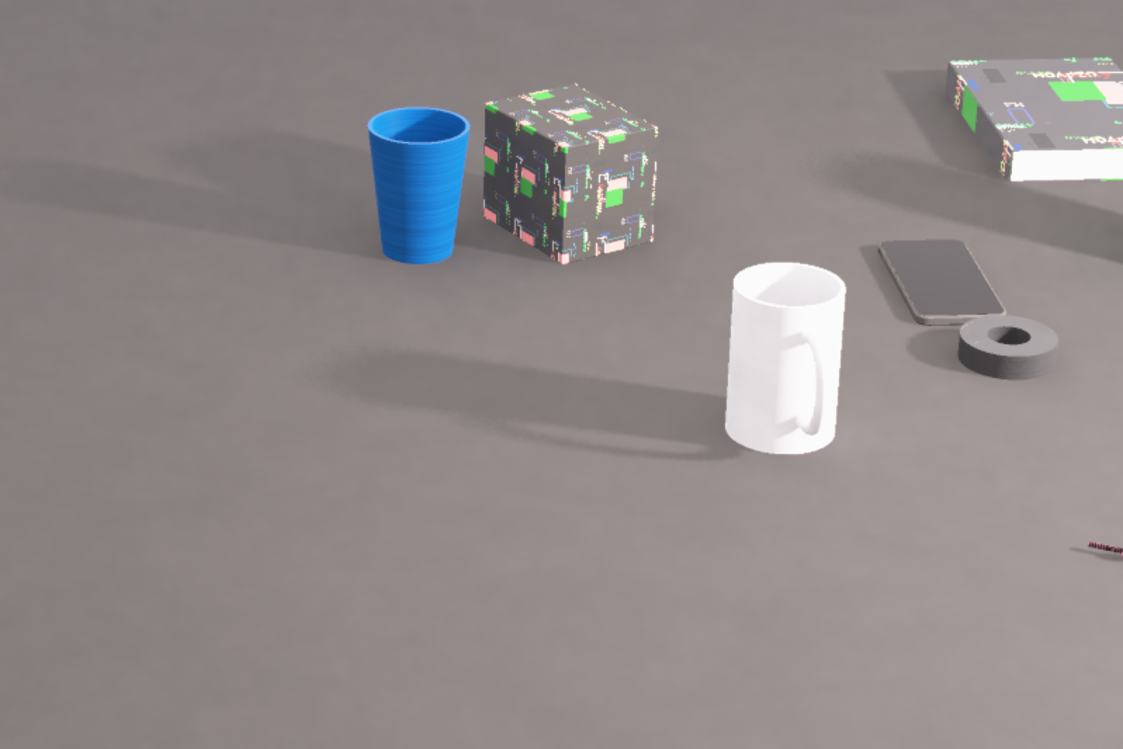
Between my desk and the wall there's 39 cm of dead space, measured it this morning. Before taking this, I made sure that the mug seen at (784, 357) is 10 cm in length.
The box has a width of 10 cm.
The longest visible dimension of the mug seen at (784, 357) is 10 cm.
